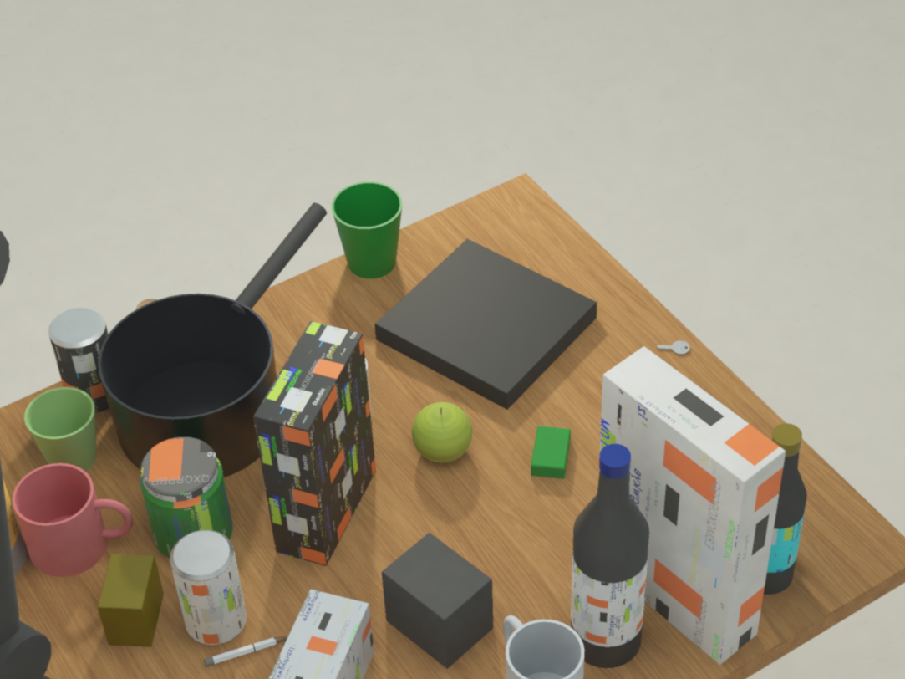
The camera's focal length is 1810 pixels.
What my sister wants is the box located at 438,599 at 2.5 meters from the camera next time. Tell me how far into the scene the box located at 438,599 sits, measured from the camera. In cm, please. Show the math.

Actual span ≈ 13.0 cm
Opposite edges: (392, 562), (484, 636)
Apparent span = √((484 − 392)² + (636 − 562)²) = 118 px
Depth = focal length × actual span ÷ apparent span = 1810 × 13.0 ÷ 118 = 199.4 cm
